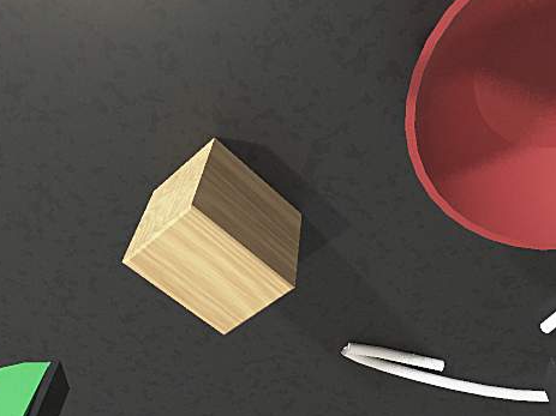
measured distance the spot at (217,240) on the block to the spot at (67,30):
9.4 cm.
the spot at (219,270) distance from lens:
22.2 cm.
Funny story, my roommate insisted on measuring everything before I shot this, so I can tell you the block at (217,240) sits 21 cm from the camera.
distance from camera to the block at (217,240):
21 cm.
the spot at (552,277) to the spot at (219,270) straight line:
15.2 cm.
